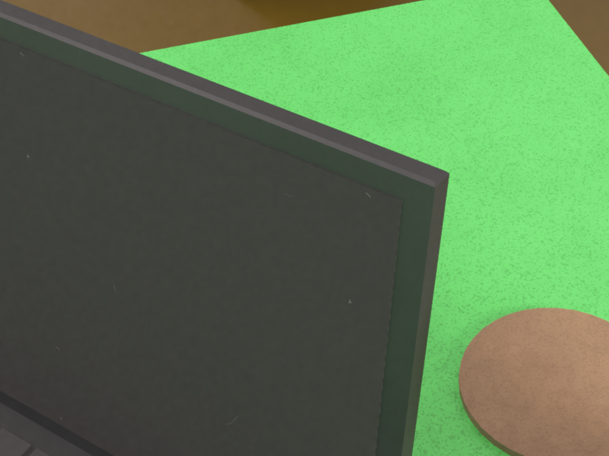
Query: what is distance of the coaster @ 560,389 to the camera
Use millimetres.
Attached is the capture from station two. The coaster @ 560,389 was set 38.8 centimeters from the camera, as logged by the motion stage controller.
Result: 388mm.
